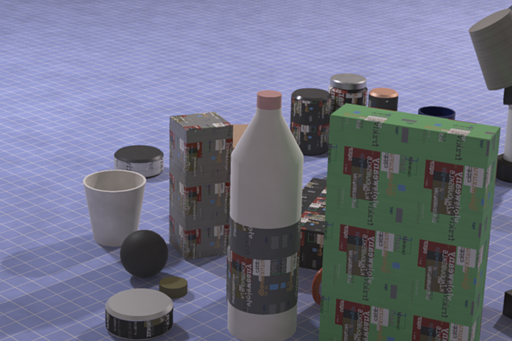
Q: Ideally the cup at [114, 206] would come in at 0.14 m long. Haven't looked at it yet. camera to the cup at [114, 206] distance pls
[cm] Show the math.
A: Real size ≈ 12.0 cm
Edge pixels: (114, 169), (114, 246)
Size in the image = 246 - 169 = 77 px
Focal length ≈ 1160 px
Distance = focal length · real size / size in the image = 1160 · 12.0 / 77 = 180.8 cm
